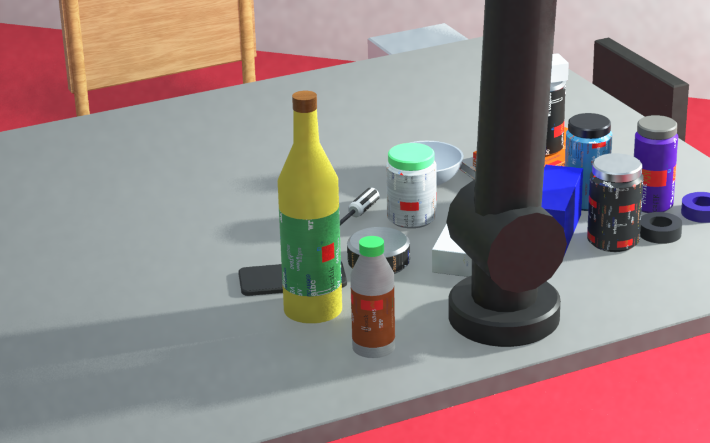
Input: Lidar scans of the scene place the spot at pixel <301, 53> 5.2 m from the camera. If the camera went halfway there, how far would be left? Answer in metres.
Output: 2.6 m
